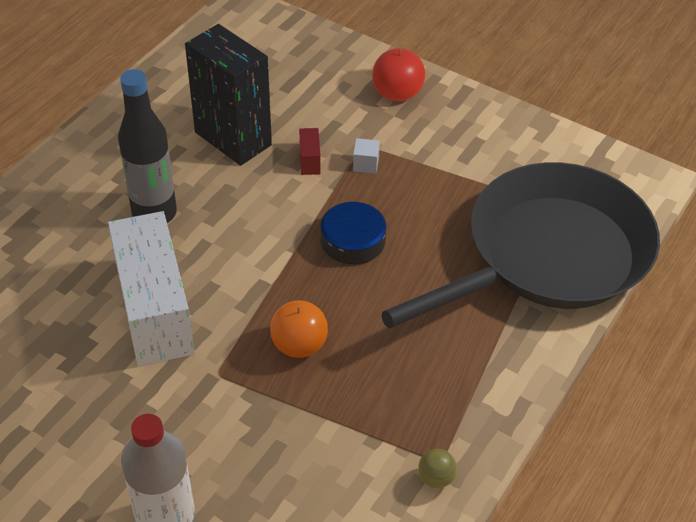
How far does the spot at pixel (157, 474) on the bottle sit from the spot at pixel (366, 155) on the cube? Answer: In the real scene, the spot at pixel (366, 155) on the cube and the spot at pixel (157, 474) on the bottle are separated by 606 mm, point to point.
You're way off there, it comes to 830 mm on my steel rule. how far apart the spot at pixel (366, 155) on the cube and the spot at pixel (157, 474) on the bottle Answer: The Euclidean distance from the spot at pixel (366, 155) on the cube to the spot at pixel (157, 474) on the bottle measures 830 mm.
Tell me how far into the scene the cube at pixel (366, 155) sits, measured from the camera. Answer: The cube at pixel (366, 155) is at a depth of 2178 mm.
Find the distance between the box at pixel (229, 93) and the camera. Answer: The camera sees the box at pixel (229, 93) at a depth of 2097 mm.
